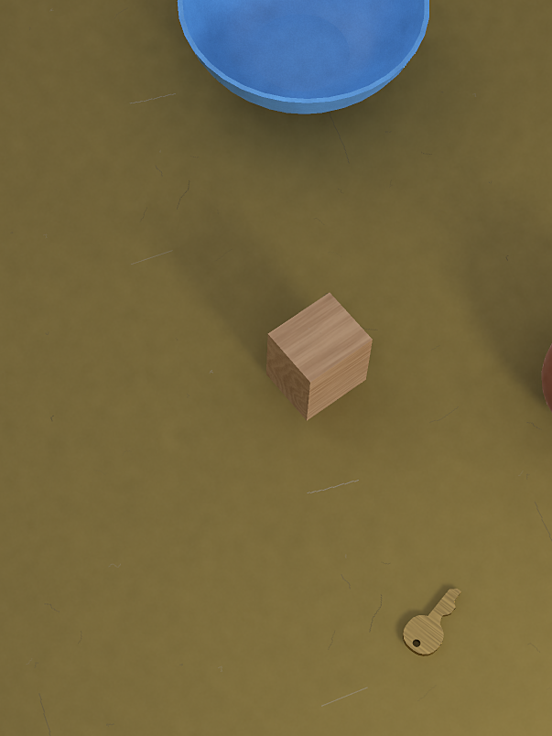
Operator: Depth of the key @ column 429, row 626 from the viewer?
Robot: Its depth is about 0.777 metres.
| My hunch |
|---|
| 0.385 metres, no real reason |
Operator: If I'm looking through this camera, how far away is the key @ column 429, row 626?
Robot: 0.777 metres, roughly.
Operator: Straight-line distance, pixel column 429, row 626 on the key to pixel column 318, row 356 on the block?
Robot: I'd say 0.149 metres.
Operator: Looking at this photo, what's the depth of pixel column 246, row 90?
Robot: 0.872 metres from the camera.
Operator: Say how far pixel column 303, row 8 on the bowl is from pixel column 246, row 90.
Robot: It comes to 0.115 metres.
